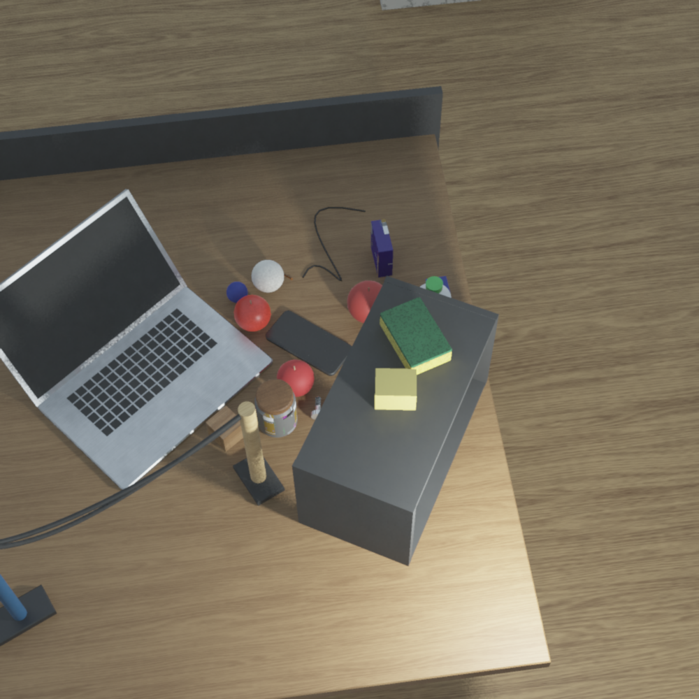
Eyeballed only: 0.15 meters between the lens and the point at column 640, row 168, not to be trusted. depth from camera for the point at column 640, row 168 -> Approx. 3.24 meters.
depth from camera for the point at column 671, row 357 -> Approx. 2.93 meters.
